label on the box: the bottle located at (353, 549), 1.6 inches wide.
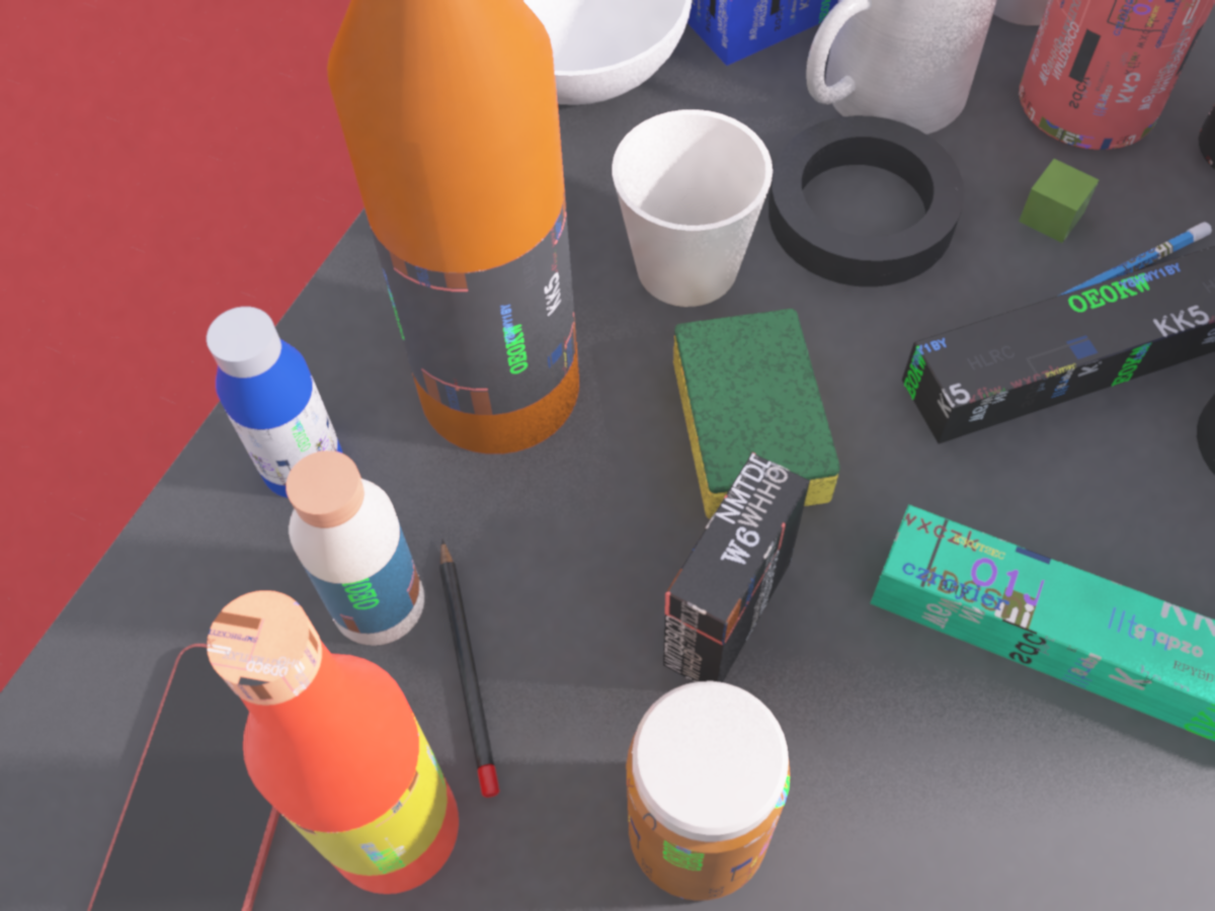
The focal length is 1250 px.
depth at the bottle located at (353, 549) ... 19.4 inches
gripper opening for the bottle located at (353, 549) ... 1.6 inches
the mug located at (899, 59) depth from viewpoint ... 26.2 inches
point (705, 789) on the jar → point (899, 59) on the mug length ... 16.6 inches
